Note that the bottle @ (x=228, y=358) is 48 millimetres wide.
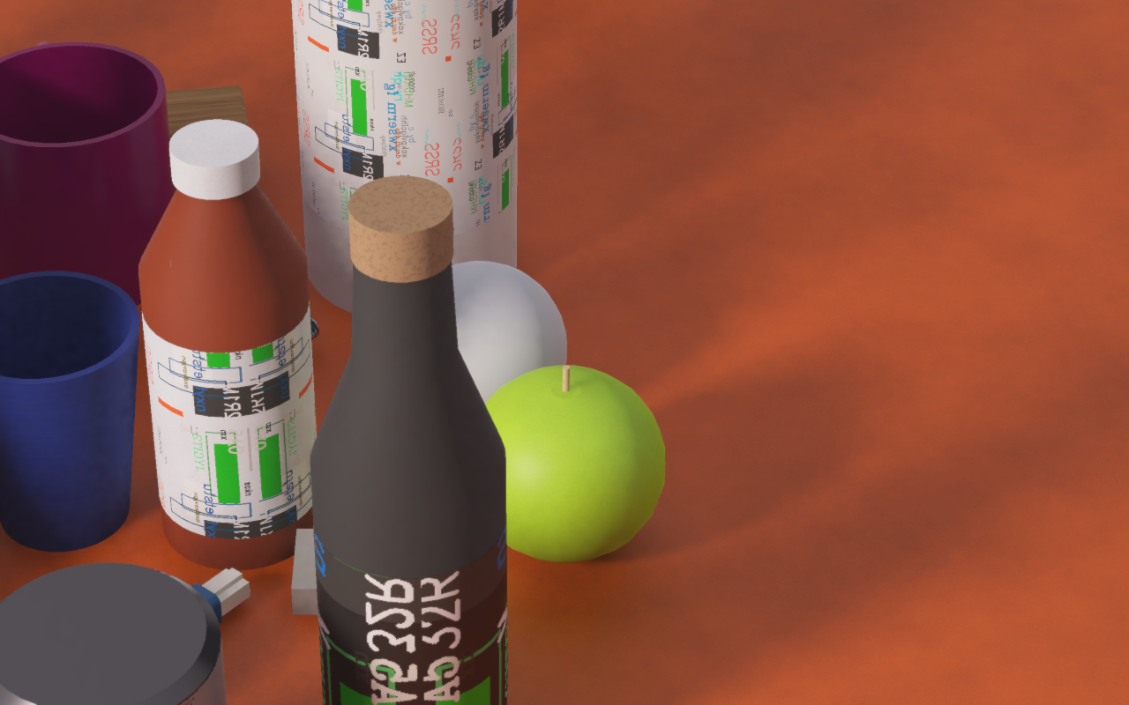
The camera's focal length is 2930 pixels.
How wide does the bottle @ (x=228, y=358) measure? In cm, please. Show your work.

Real size = 4.8 cm, as given
No estimate is needed, so the answer is 4.8 cm.
